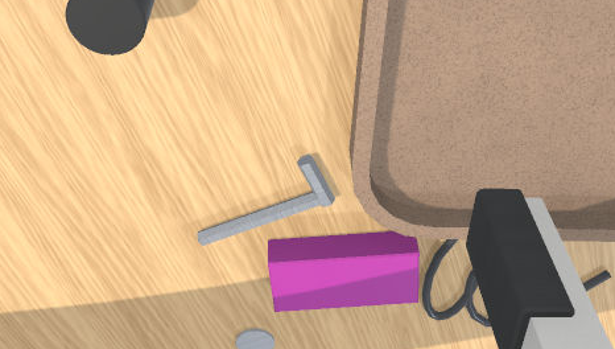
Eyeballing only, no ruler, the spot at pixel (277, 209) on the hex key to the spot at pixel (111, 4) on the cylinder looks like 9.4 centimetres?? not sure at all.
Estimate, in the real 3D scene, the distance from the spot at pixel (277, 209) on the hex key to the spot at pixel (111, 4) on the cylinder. ~12.9 centimetres
